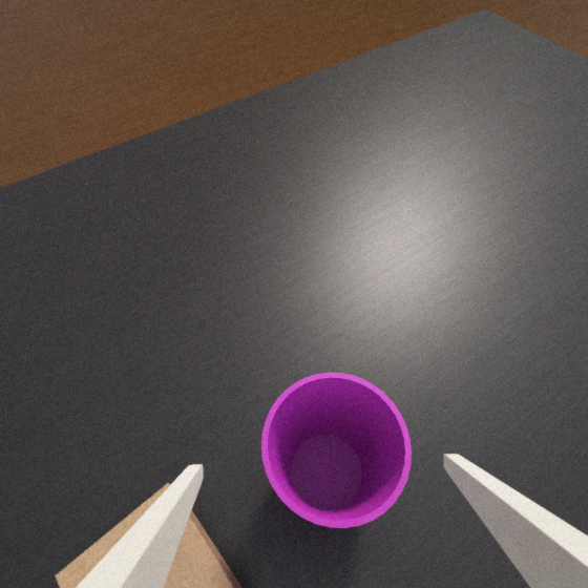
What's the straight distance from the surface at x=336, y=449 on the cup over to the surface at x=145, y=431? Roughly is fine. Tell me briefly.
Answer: 13 cm
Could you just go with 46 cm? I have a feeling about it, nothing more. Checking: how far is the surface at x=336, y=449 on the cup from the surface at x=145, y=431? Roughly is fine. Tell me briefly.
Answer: 13 cm or so.
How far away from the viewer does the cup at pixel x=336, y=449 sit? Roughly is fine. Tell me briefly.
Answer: The depth is 27 cm.
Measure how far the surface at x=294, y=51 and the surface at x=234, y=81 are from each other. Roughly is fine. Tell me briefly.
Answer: It's about 45 cm.
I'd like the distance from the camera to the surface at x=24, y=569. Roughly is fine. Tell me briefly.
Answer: Looks like 24 cm.
